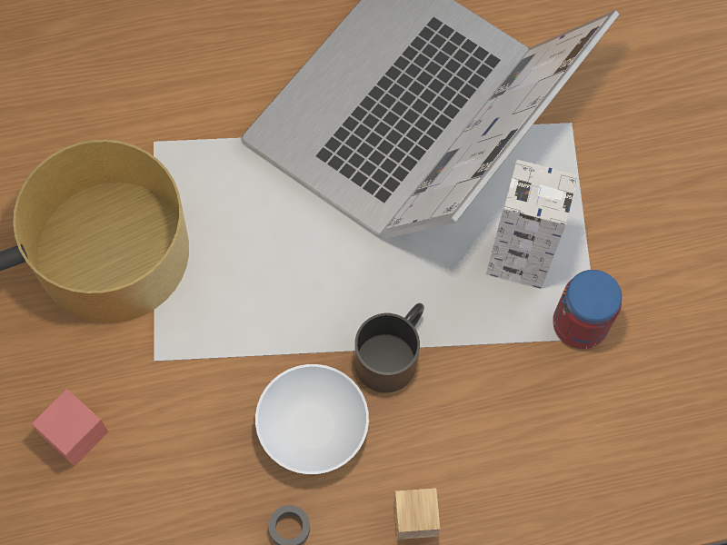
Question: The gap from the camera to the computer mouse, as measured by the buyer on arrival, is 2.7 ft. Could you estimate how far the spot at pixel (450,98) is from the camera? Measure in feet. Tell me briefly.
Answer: Estimated at 5.9 ft.

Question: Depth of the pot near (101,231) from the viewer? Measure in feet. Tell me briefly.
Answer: 5.7 ft, roughly.

